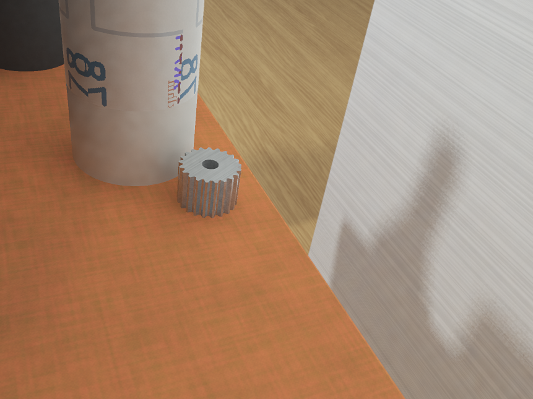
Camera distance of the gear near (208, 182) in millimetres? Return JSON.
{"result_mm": 236}

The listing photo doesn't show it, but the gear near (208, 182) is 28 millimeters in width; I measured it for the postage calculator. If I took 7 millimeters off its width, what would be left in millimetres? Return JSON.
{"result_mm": 21}

